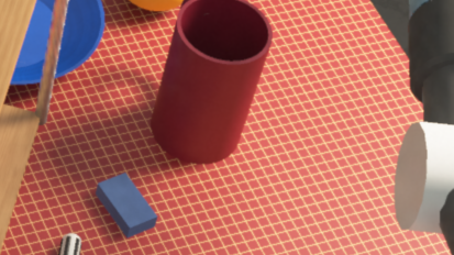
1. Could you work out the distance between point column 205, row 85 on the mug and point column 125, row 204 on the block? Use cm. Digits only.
10.4
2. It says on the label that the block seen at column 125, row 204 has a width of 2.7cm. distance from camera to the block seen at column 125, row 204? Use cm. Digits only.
118.8
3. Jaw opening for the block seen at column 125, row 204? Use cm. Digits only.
2.7
